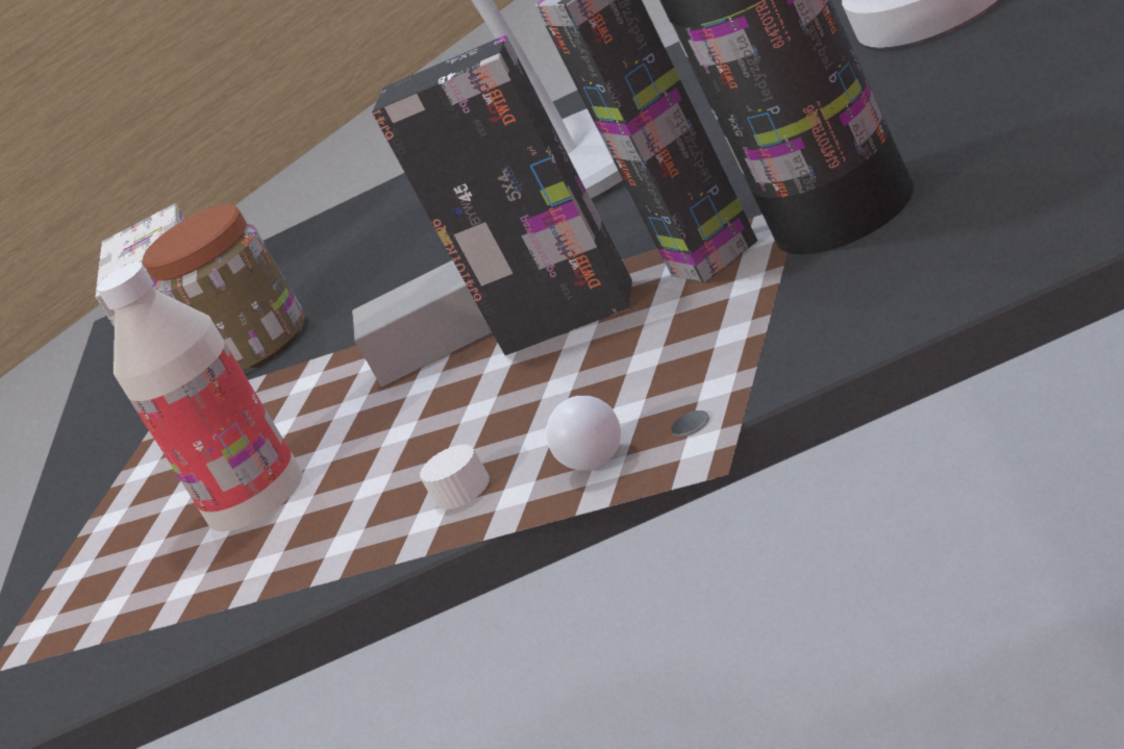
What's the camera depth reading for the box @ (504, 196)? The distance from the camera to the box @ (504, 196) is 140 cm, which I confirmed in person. 140 cm.
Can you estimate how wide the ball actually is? 4.2 cm wide.
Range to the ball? 123.3 cm.
